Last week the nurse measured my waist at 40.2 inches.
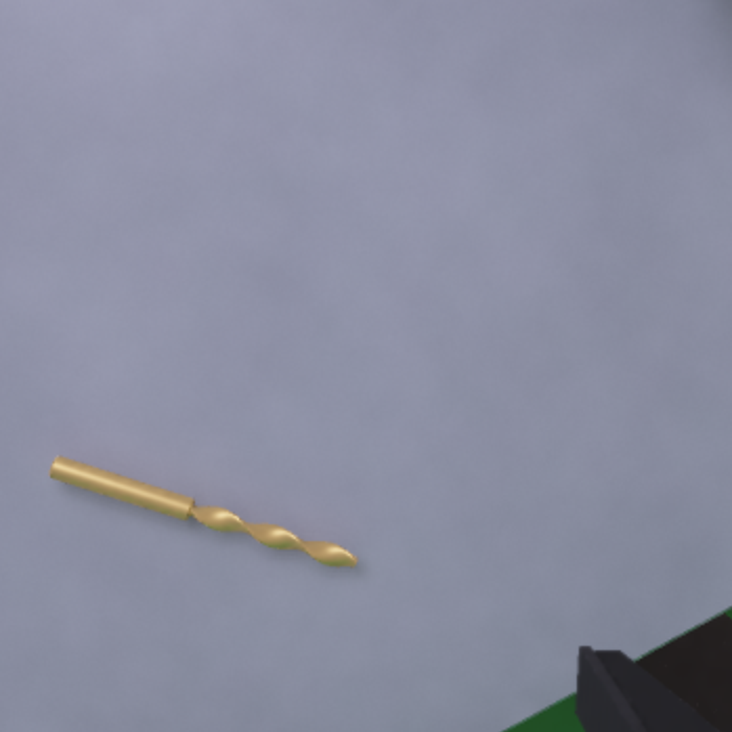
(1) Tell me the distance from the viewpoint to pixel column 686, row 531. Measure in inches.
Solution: Pixel column 686, row 531 has a depth from the camera of 8.7 inches.
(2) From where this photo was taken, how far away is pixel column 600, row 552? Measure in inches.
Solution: Seen from the camera, pixel column 600, row 552 lies at a depth of 8.7 inches.
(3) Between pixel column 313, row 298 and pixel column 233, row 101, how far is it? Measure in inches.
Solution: Measured point to point, pixel column 233, row 101 and pixel column 313, row 298 are 2 inches apart.
